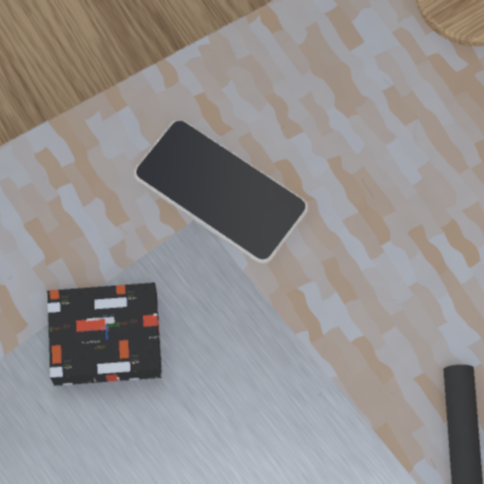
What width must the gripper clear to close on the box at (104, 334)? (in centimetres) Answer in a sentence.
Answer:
My estimate is 8.9 cm.
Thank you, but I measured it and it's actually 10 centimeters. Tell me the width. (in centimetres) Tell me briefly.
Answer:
10 cm
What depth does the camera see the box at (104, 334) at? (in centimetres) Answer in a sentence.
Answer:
The camera is 132.9 cm from the box at (104, 334).
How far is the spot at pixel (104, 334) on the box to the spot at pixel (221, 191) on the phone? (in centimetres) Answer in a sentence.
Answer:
I get 18.5 cm.
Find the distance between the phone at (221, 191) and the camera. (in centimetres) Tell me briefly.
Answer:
140.1 cm from the camera.
